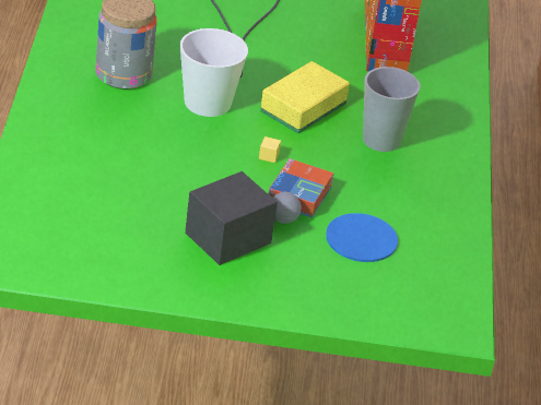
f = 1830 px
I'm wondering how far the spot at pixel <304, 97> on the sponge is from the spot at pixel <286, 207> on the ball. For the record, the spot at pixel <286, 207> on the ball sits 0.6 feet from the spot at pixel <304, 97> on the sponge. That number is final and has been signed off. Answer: 0.6 feet
